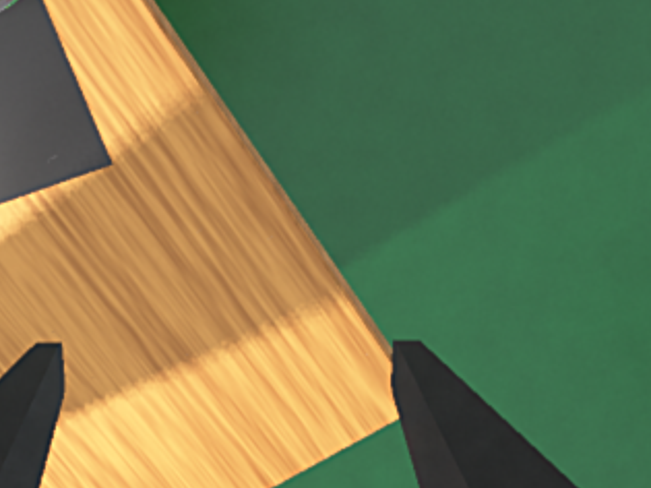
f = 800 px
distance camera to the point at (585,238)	140.7 centimeters
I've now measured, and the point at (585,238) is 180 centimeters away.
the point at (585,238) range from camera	180 centimeters
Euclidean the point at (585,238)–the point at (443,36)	54.5 centimeters
